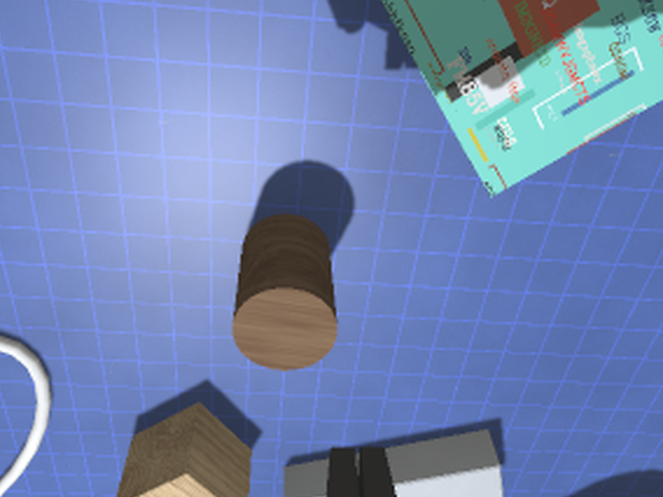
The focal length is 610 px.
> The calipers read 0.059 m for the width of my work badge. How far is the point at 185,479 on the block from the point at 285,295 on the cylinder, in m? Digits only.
0.111
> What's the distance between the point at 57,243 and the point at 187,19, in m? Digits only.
0.101
